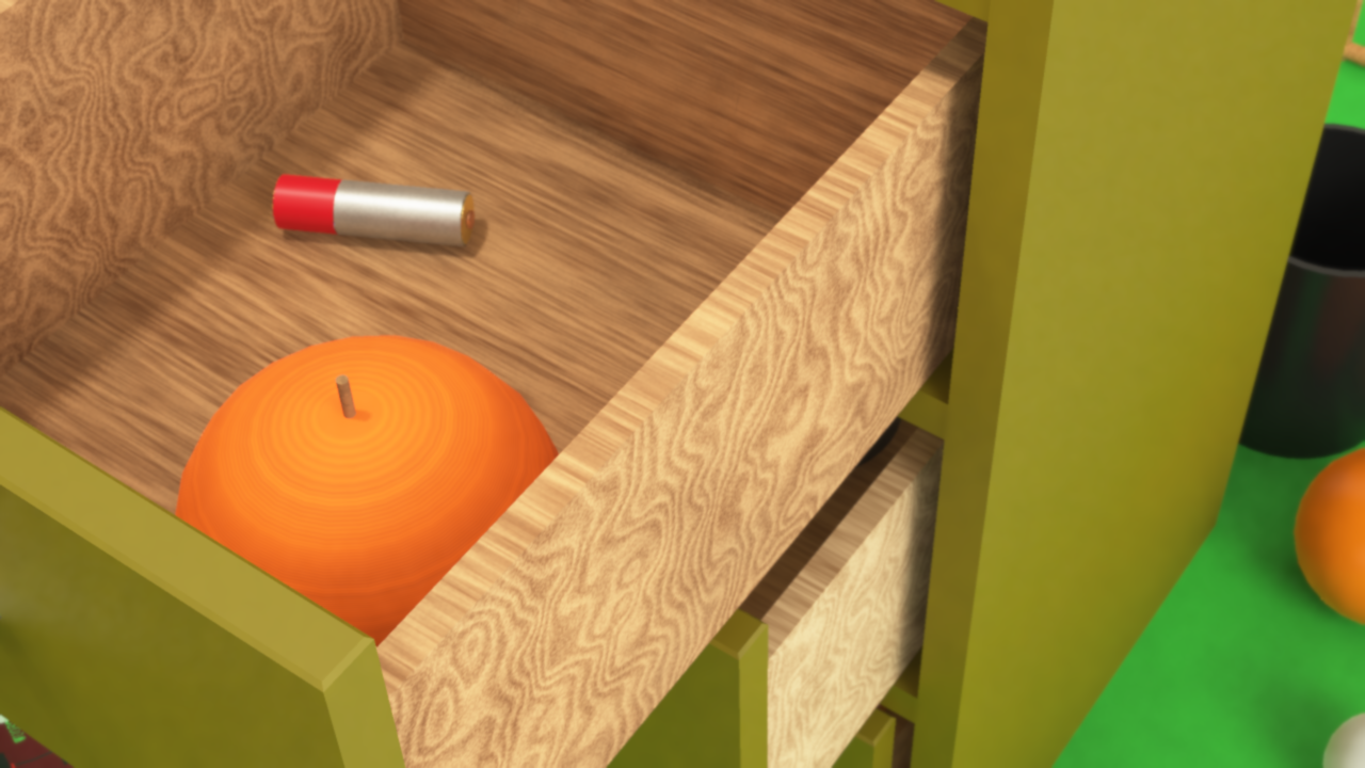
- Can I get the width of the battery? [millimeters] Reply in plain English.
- The battery: about 14 mm.
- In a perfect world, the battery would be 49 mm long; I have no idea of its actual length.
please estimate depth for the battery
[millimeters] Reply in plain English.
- Roughly 540 mm from the viewpoint.
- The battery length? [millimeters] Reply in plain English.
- Probably 52 mm.
